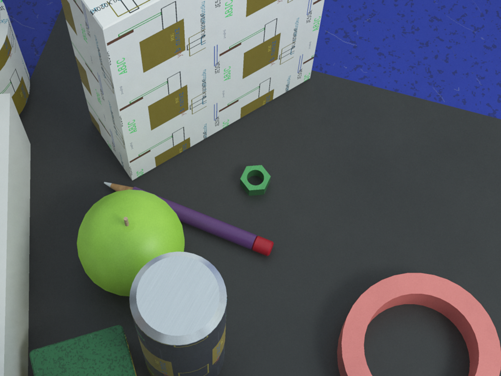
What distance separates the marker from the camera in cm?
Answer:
64.5
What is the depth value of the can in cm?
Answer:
49.1
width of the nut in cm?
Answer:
2.2
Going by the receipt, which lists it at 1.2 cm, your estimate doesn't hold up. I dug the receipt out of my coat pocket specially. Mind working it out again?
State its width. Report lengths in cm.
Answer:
1.2
